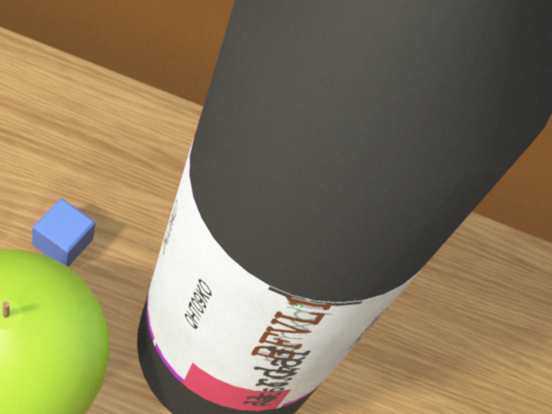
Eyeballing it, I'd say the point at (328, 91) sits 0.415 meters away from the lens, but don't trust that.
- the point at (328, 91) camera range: 0.215 meters
